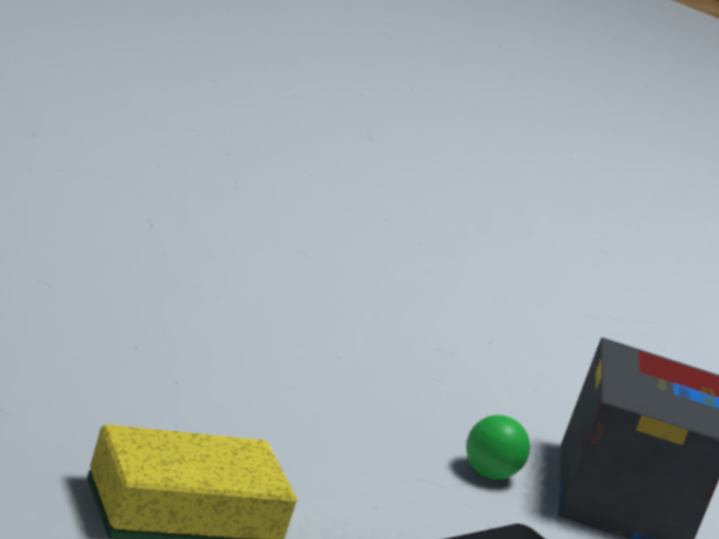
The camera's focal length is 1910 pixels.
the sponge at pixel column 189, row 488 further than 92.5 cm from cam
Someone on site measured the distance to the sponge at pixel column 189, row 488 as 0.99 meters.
yes
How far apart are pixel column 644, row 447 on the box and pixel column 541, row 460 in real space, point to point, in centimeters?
10.5 cm
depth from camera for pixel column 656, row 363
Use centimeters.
120.8 cm
